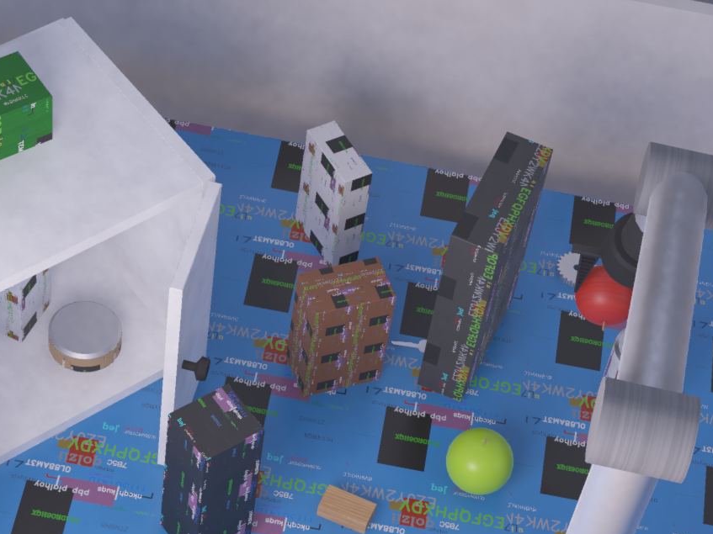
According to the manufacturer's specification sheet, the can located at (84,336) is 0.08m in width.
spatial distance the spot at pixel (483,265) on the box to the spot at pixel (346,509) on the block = 0.3m
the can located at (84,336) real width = 0.08m
